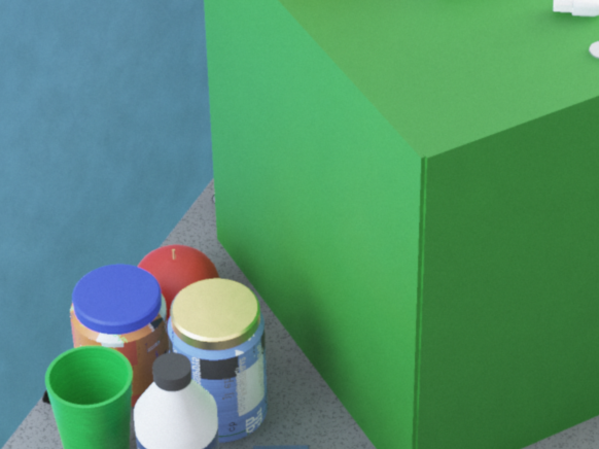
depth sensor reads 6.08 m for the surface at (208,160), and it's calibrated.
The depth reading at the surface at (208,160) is 6.08 m.
